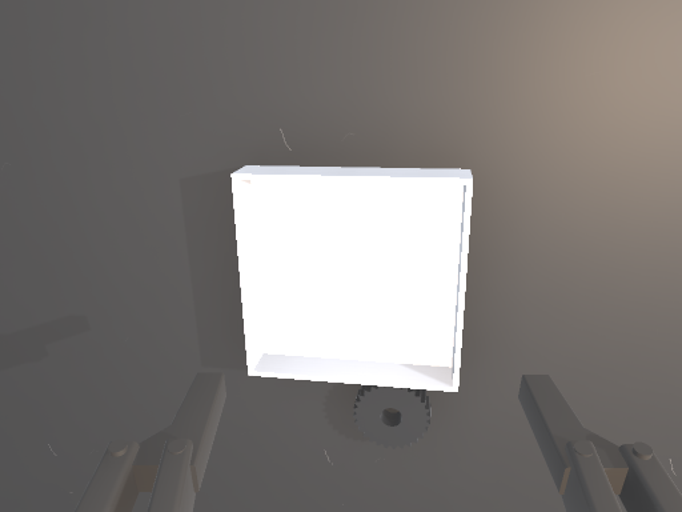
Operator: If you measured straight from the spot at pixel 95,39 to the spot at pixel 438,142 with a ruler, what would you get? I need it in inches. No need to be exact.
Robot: Approx. 8 inches
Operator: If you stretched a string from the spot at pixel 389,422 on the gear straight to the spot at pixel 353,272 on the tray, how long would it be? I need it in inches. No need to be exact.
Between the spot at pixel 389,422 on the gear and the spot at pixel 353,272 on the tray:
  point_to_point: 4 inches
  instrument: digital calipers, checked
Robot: 4 inches
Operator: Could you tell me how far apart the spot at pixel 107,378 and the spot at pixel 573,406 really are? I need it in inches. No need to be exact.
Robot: Approx. 12 inches
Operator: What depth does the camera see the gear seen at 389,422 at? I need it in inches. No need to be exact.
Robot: Approx. 14 inches
